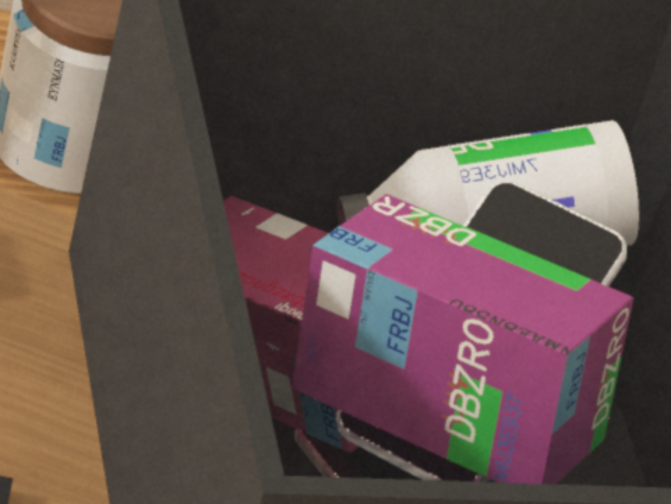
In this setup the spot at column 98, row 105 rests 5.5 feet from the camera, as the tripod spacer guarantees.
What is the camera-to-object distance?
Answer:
5.5 feet
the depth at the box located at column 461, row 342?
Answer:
4.5 feet
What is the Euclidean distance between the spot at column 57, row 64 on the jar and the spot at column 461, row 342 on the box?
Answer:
1.3 feet
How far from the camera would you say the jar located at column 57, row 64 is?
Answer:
5.5 feet
